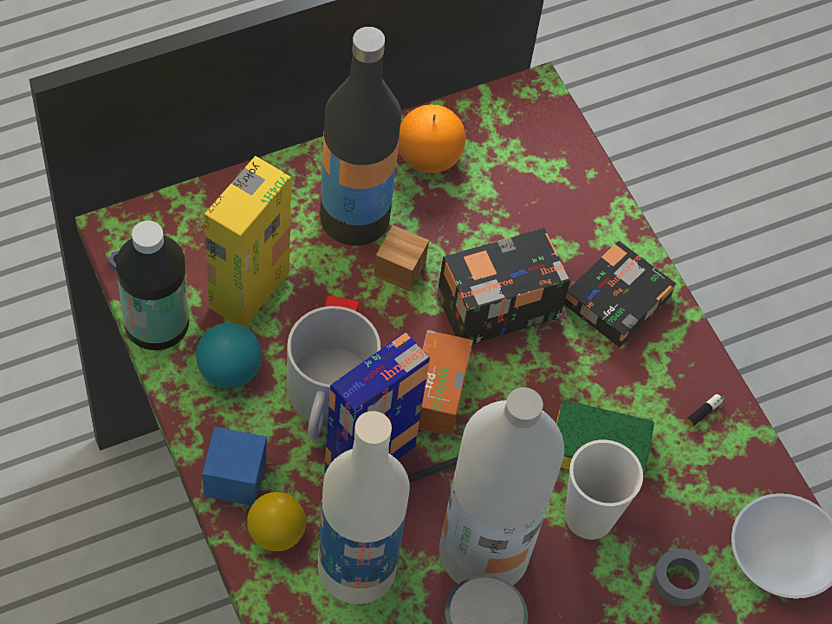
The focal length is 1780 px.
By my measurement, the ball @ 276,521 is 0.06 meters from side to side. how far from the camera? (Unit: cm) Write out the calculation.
Physical span = 6.0 cm (from the question)
Opposite edges: (247, 521), (305, 521)
Span in pixels = 305 − 247 = 58 px
Distance from the camera = focal length × physical span ÷ span in pixels = 1780 × 6.0 ÷ 58 = 184.1 cm
